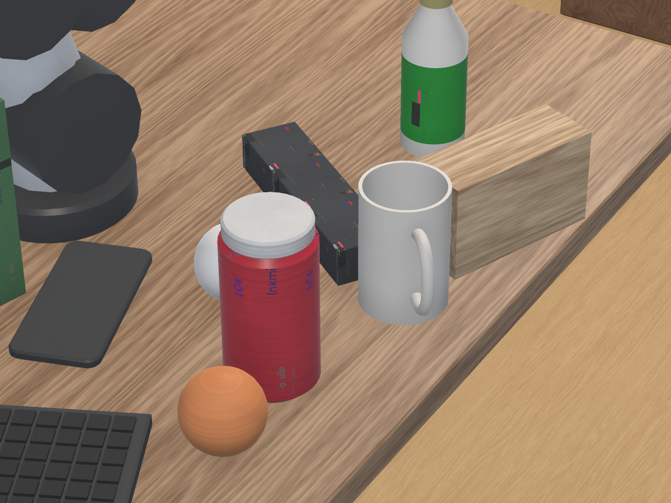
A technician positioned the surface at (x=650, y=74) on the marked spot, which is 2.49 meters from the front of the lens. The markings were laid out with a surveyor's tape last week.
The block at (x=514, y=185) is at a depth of 2.14 meters.
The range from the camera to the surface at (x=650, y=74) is 2.49 meters.
